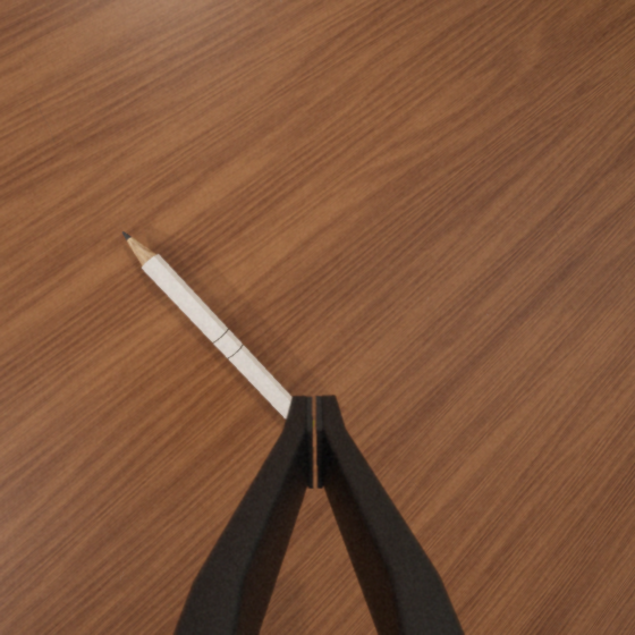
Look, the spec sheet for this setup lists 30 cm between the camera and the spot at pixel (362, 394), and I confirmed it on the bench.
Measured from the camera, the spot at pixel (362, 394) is 30 cm away.
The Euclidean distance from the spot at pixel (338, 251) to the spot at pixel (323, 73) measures 12 cm.
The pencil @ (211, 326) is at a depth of 26 cm.
